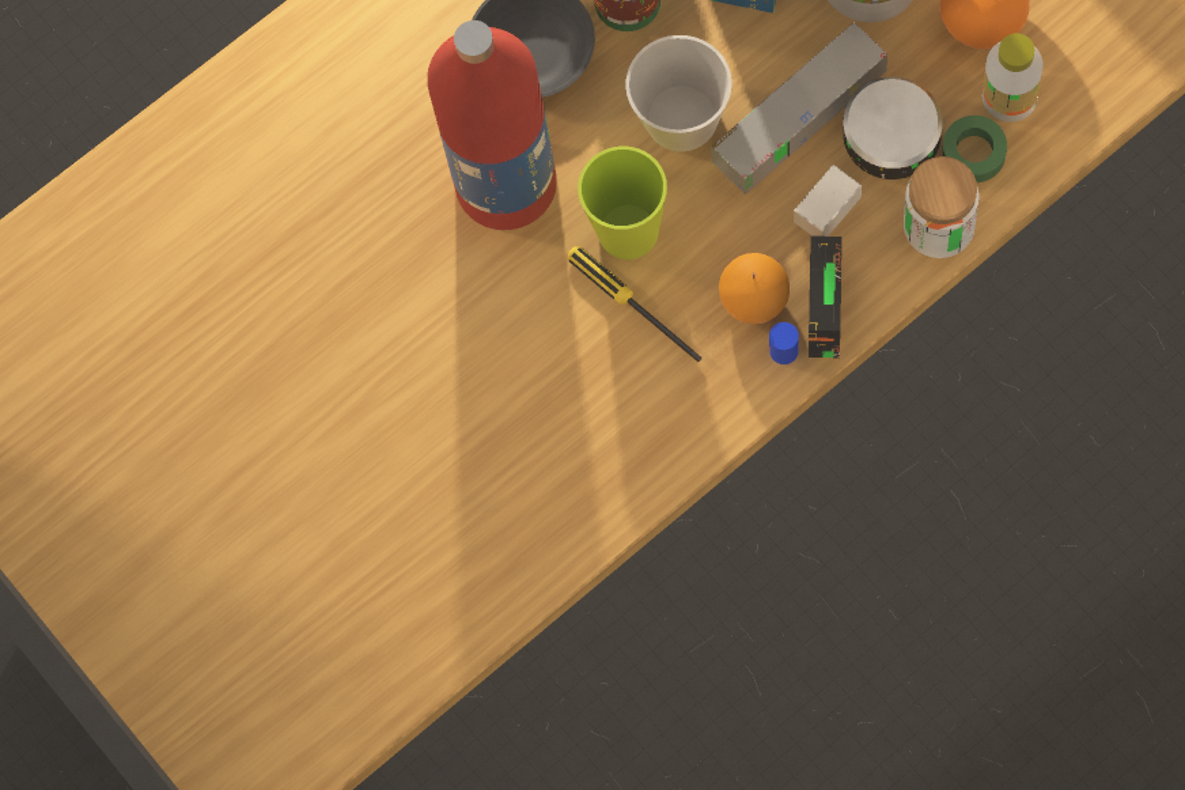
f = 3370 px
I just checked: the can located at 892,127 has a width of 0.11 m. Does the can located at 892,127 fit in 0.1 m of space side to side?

no

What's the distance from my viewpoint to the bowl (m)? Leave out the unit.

3.88

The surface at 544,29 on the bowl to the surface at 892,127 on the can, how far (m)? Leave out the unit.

0.42

